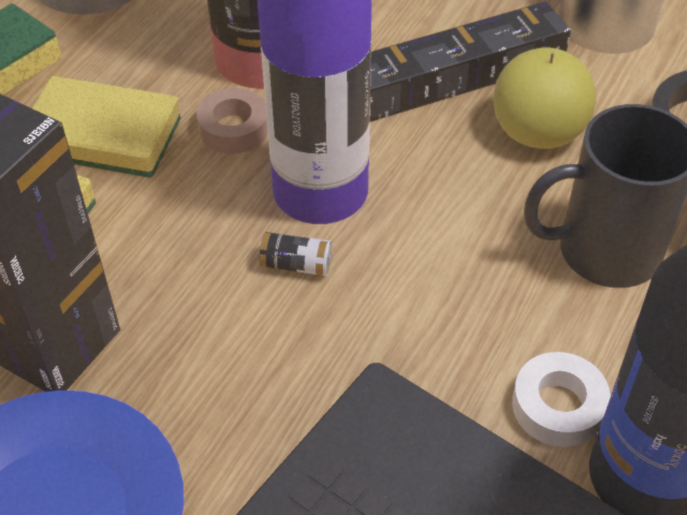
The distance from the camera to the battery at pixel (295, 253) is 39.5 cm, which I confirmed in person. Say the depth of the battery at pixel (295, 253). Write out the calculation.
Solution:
Distance from the camera ≈ 39.5 cm (your figure)
Answer: 39.5 cm
